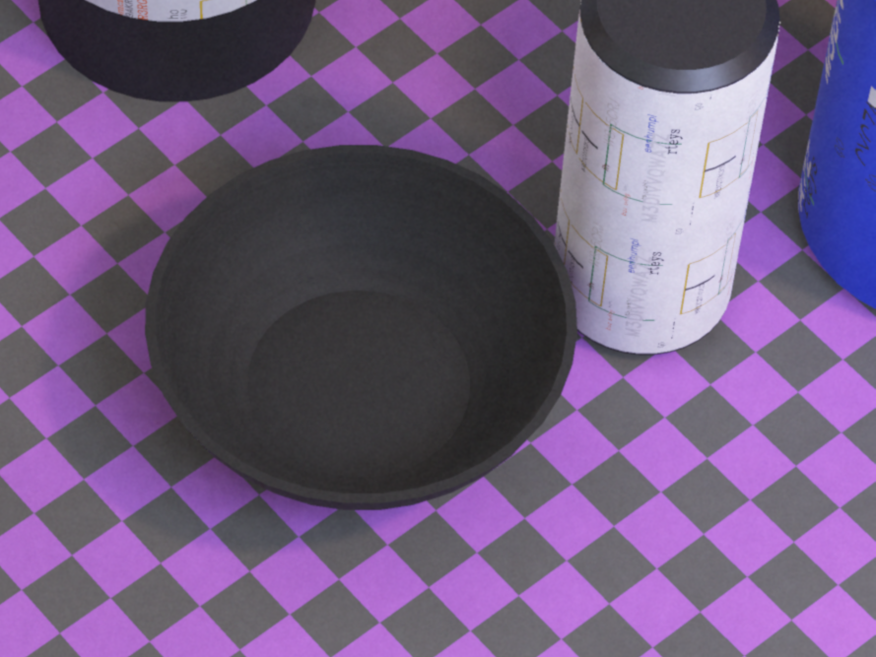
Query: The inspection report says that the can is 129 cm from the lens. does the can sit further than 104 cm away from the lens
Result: yes
